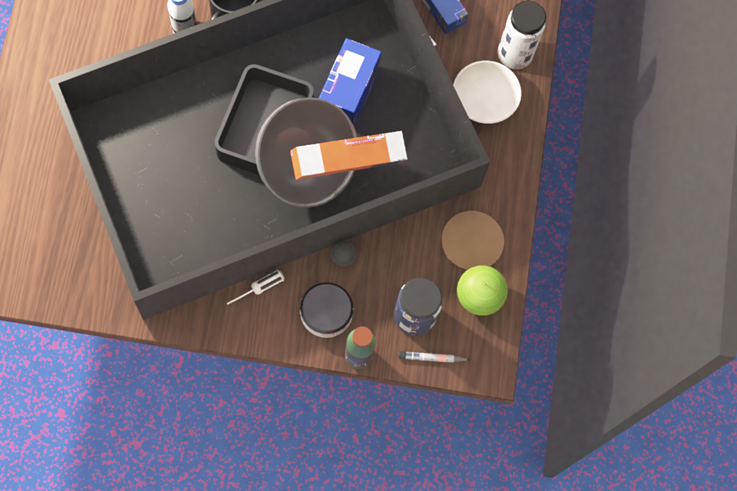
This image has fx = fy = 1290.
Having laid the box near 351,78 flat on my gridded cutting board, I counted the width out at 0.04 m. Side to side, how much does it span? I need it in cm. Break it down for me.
True size ≈ 4.0 cm (given)
Answer: 4.0 cm
